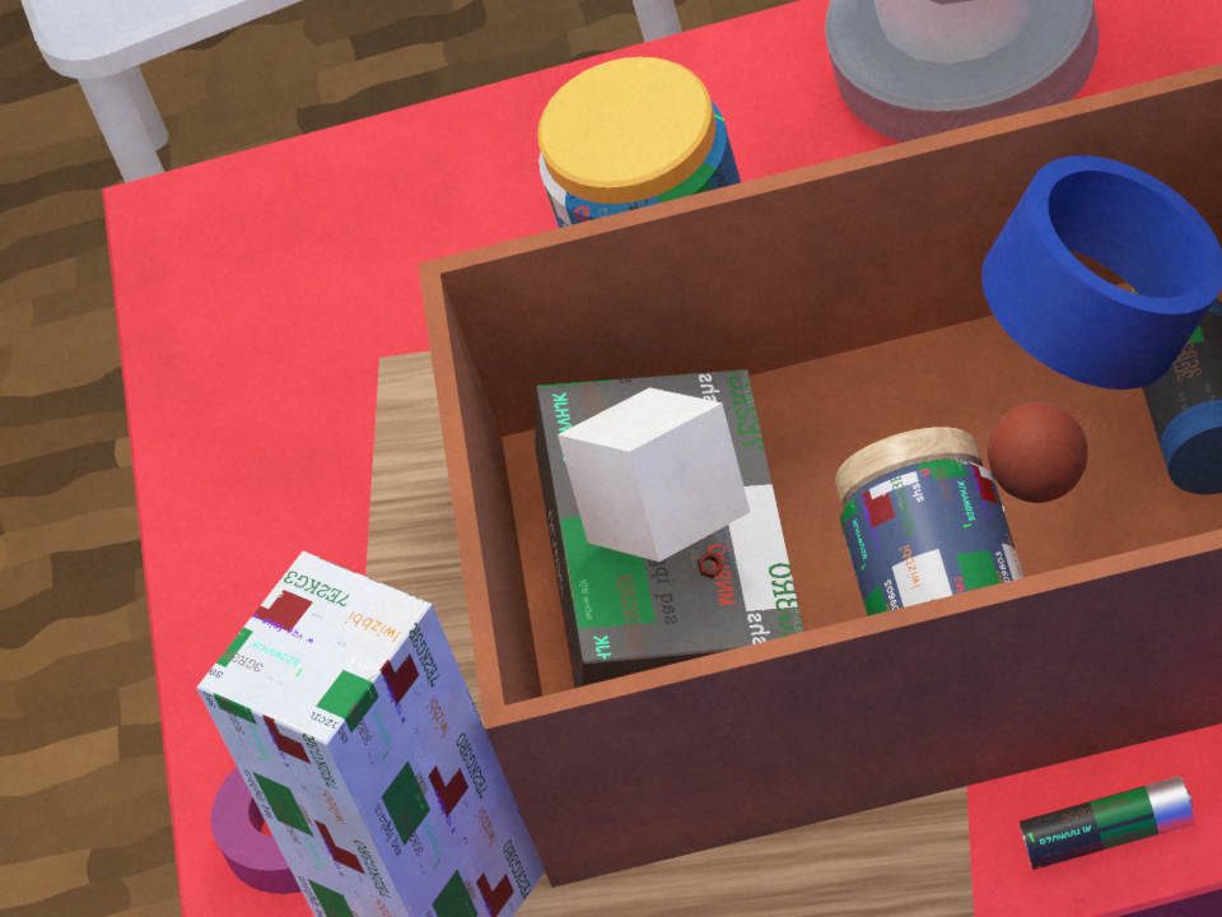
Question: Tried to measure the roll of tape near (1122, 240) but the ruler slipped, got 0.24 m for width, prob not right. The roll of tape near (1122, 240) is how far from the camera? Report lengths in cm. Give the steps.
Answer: Real span ≈ 9.2 cm
Edge pixels: (1010, 216), (1194, 329)
Apparent span = √((1194 − 1010)² + (329 − 216)²) = 216 px
Focal length ≈ 3850 px
Depth = focal length × real span / apparent span = 3850 × 9.2 / 216 = 164.0 cm
